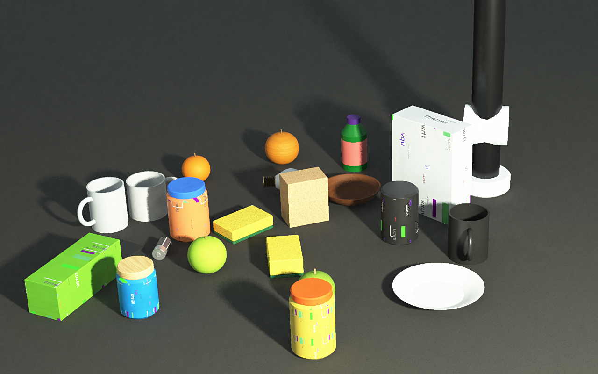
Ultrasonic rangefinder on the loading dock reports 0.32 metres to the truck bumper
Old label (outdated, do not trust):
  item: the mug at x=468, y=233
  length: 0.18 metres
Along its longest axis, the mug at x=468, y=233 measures 0.12 metres.
